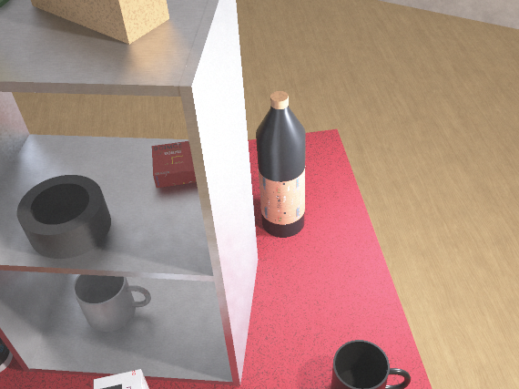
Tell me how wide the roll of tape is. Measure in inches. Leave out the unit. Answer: 4.2
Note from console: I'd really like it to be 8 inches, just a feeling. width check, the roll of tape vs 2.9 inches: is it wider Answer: Yes.
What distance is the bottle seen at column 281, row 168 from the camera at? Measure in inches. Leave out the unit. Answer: 40.7
